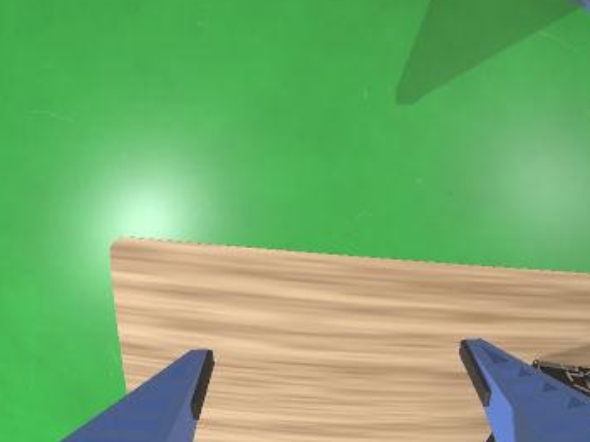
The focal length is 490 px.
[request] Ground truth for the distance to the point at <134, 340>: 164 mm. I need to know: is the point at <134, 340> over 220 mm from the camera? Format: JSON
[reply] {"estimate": false}
